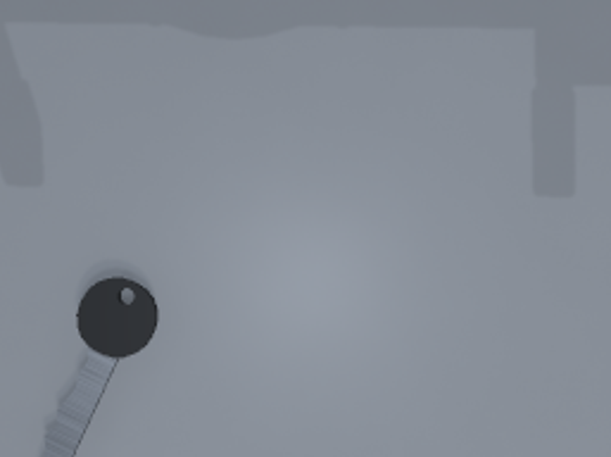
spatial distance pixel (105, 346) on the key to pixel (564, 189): 115 millimetres
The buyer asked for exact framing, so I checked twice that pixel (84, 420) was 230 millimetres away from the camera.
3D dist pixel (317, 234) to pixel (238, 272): 21 millimetres
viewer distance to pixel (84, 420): 230 millimetres
